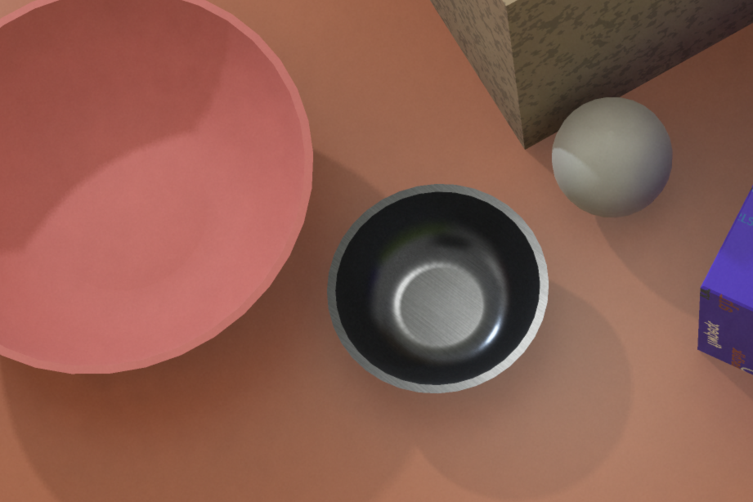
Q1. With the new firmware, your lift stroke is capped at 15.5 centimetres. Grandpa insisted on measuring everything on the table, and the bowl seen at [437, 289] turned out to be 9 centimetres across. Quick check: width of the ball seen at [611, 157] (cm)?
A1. Approximately 4.9 cm.

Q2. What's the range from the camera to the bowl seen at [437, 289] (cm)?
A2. Approximately 105.4 cm.

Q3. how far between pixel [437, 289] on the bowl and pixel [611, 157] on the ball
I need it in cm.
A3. Approximately 9.4 cm.

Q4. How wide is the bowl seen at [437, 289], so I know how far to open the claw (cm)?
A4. 9 cm.

